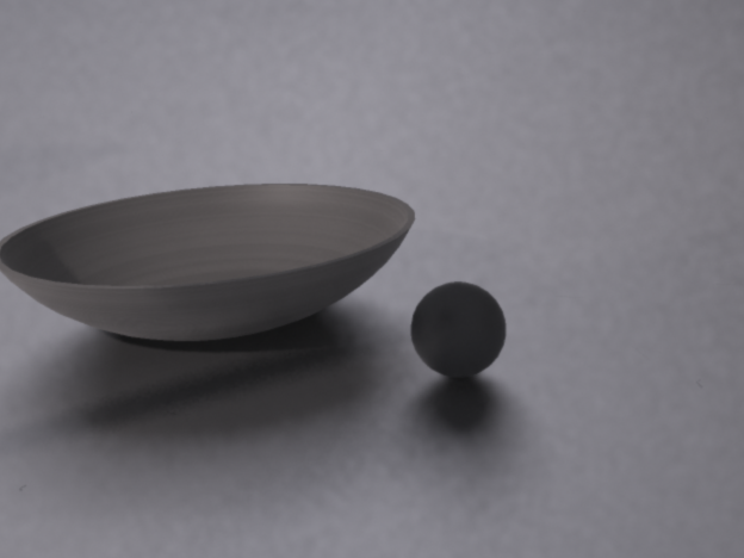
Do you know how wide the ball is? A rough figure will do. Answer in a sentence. Measured across, the ball comes to 3 cm.
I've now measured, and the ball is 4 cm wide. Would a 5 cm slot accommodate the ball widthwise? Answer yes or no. Yes
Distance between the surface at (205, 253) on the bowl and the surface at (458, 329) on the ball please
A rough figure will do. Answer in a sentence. Measured point to point, the surface at (205, 253) on the bowl and the surface at (458, 329) on the ball are 25 cm apart.
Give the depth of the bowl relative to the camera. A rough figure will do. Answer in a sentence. The bowl has a depth from the camera of 75 cm.
